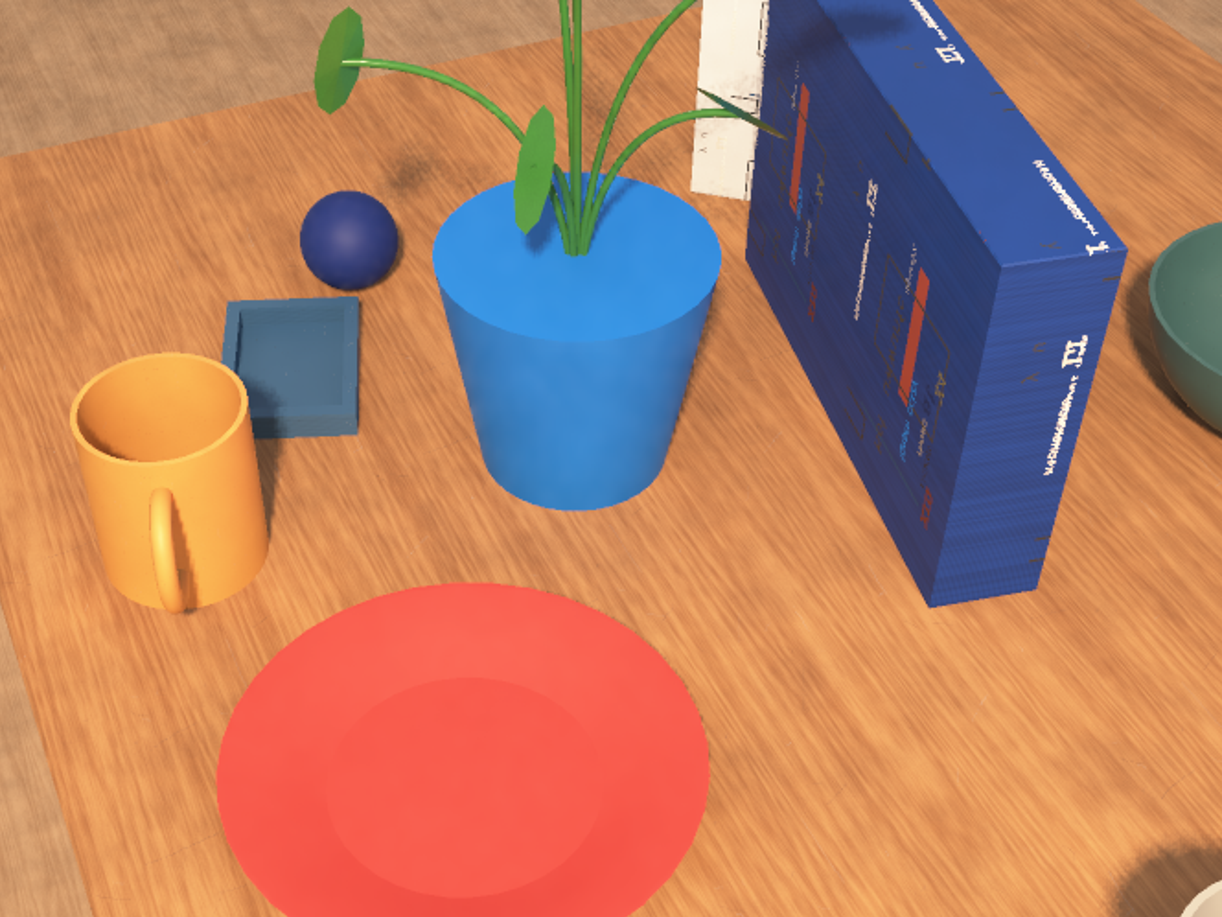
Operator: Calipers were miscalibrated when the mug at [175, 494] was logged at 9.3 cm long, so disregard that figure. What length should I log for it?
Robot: 12.2 cm
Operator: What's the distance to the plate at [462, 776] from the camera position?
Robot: 80.3 cm
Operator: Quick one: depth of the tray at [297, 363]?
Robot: 101.1 cm
